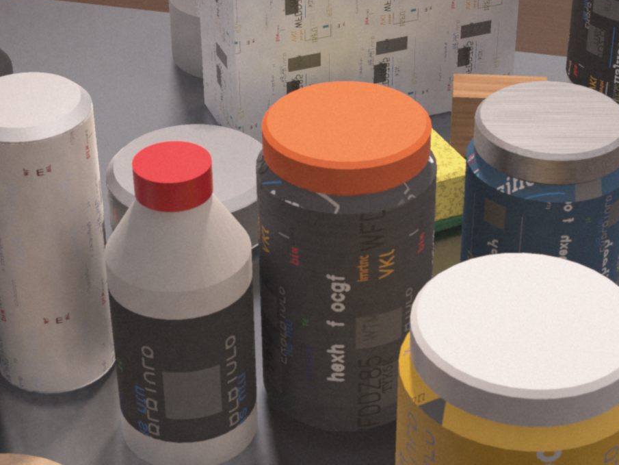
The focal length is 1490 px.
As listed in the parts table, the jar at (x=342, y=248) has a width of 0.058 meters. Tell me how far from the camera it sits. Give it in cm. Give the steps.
Physical size ≈ 5.8 cm (from the question)
Edge pixels: (258, 256), (432, 256)
Apparent size = 432 − 258 = 174 px
Distance from the camera = focal length × physical size / apparent size = 1490 × 5.8 / 174 = 49.7 cm
